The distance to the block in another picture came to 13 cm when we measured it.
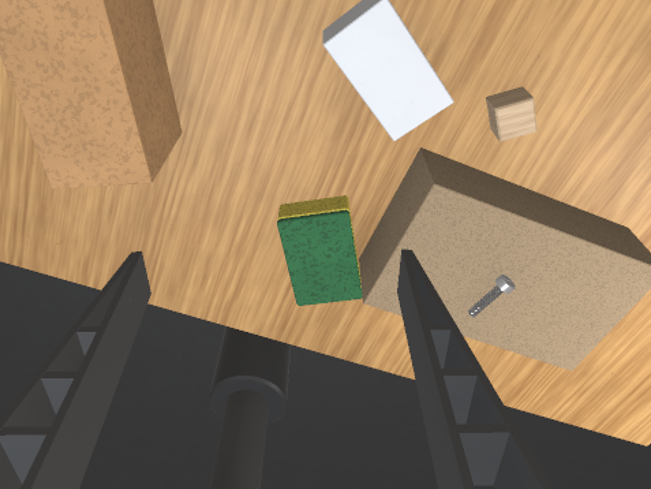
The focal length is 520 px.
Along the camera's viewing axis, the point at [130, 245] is 51 cm out.
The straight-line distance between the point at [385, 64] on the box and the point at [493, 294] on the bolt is 21 cm.
